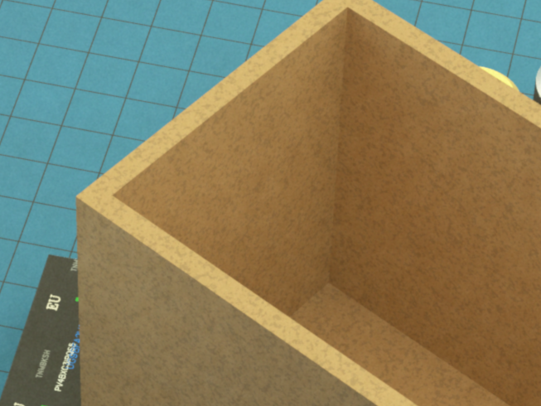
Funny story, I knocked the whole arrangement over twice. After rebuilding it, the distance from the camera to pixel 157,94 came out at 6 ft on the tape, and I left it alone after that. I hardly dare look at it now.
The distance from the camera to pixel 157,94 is 6 ft.
